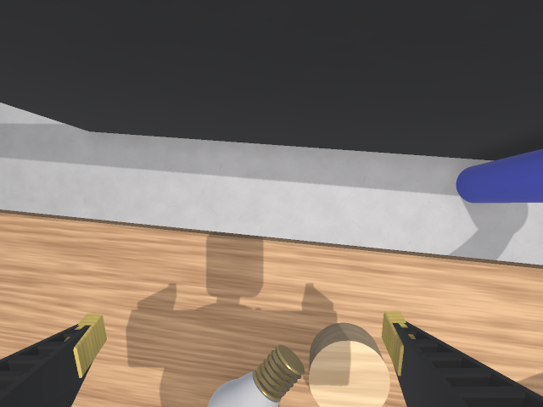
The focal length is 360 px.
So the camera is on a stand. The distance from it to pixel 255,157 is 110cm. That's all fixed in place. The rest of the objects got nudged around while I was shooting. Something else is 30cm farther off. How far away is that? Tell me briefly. That would be 140cm.
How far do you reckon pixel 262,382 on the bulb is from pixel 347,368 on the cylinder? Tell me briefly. Straight line: 6.7cm.
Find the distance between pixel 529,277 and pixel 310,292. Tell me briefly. 17.9cm
